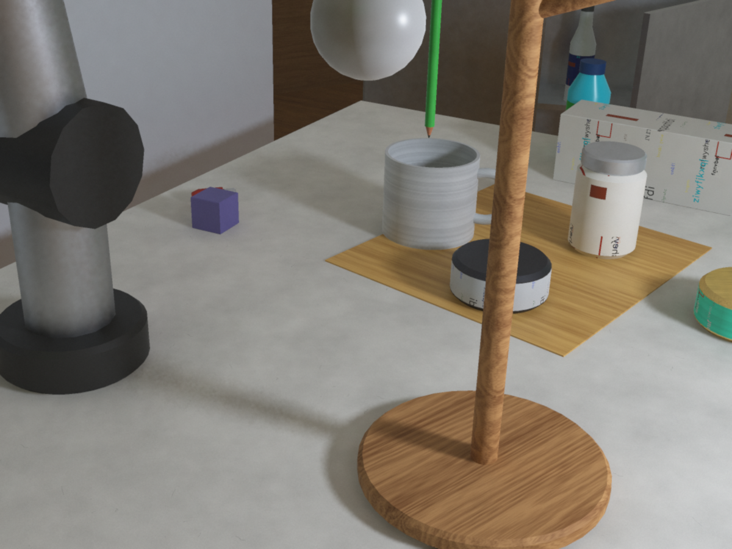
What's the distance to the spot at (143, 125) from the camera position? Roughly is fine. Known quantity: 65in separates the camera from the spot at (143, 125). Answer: 65in
